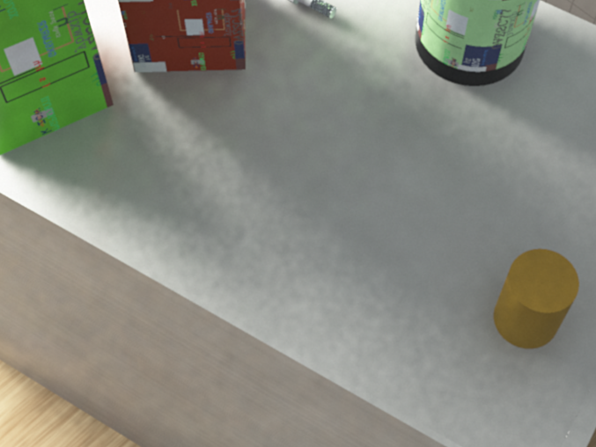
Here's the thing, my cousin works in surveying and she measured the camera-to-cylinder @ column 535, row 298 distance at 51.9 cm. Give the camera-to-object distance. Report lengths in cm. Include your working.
Distance from the camera ≈ 51.9 cm (your figure)
So the depth is 51.9 cm.
